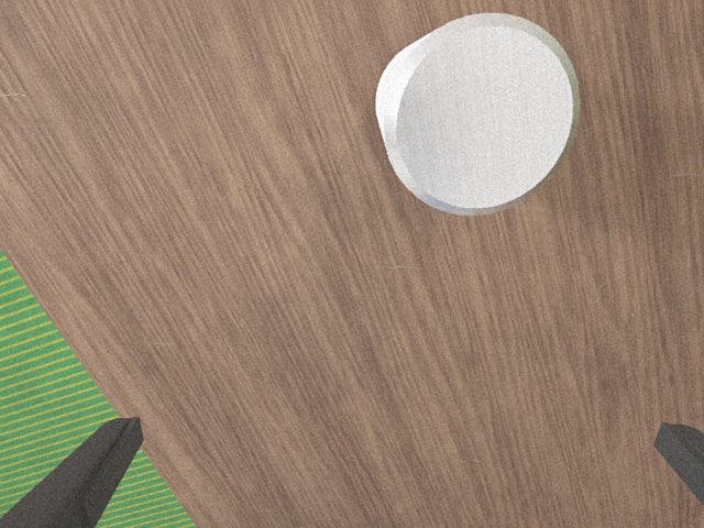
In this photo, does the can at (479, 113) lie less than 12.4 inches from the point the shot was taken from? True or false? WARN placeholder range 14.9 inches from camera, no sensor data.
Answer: True.
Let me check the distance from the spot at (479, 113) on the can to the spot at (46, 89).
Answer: 10.1 inches.
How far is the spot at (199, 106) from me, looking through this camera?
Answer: 10.5 inches.
